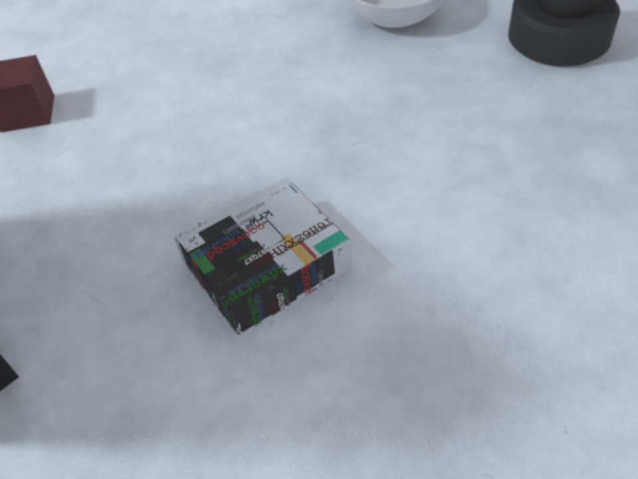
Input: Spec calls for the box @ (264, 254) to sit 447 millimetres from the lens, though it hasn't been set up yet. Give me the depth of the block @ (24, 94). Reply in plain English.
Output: The distance between the lens and the block @ (24, 94) is 519 millimetres.
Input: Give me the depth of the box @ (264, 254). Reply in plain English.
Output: The z-distance from the camera to the box @ (264, 254) is 398 millimetres.
